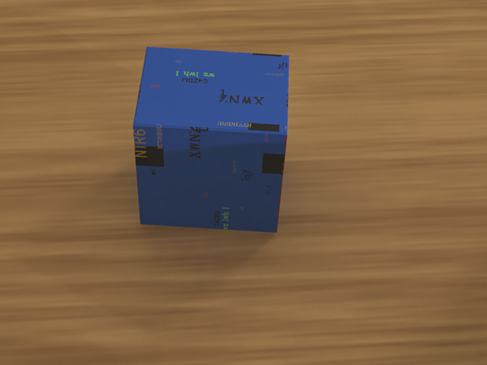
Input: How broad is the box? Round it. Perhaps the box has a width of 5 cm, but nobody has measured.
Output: Roughly 6 cm.
